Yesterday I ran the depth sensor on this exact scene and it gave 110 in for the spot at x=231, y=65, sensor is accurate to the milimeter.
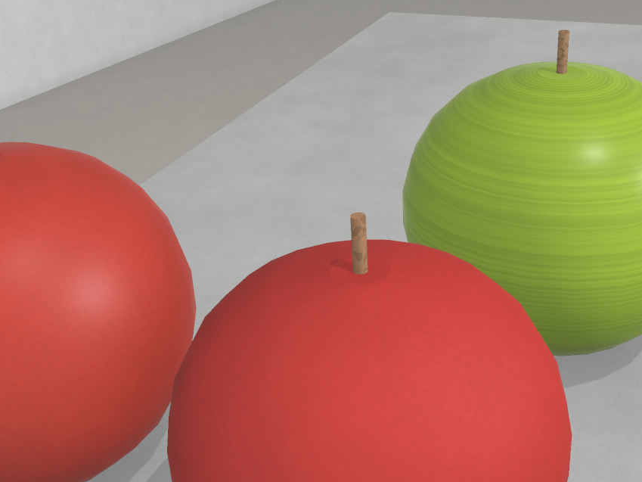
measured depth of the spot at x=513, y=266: 6.4 in
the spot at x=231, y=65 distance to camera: 110 in
